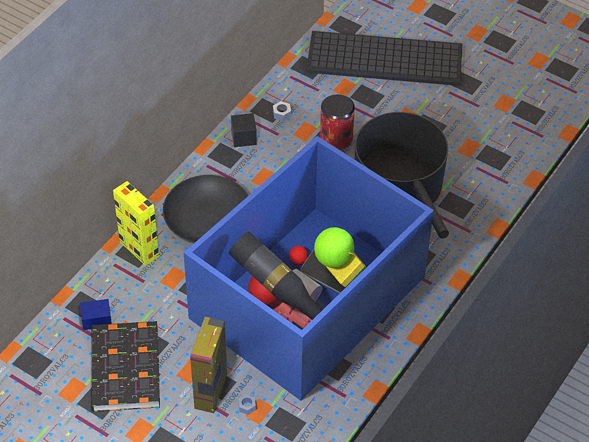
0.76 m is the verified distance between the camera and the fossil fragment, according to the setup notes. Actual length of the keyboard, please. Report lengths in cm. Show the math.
Distance ≈ 348.2 cm
Opposite edges: (309, 51), (461, 64)
Size in the image = √((461 − 309)² + (64 − 51)²) = 153 px
Focal length ≈ 1490 px
Actual size = distance × size in the image / focal length = 348.2 × 153 / 1490 = 35.8 cm
